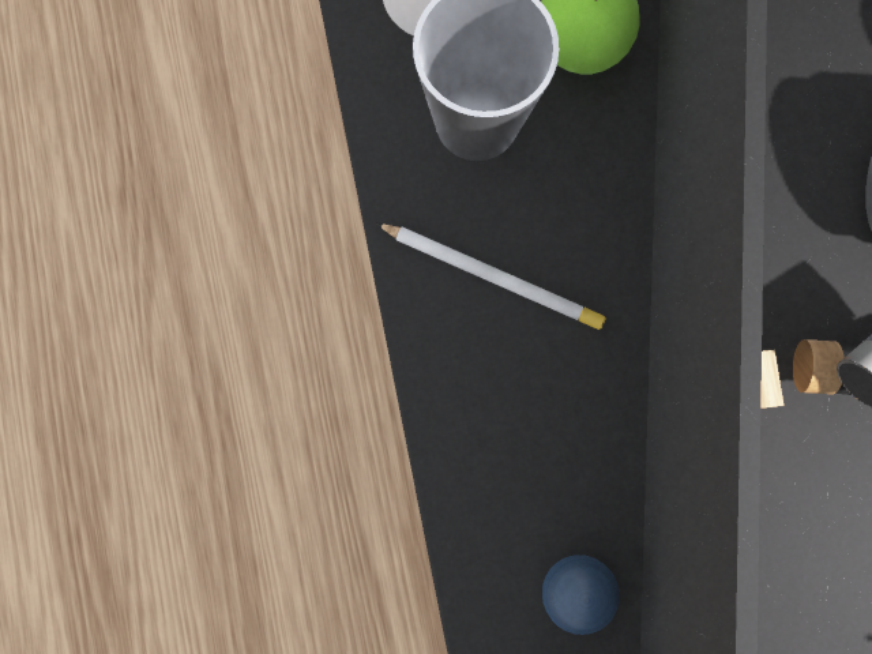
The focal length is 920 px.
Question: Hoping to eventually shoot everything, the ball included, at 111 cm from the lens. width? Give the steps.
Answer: Depth: about 50.4 cm
Endpoints: (552, 567), (608, 623)
Apparent span = sqrt((608 - 552)^2 + (623 - 567)^2) = 79 px
True span = depth * apparent span / focal length = 50.4 * 79 / 920 = 4.3 cm
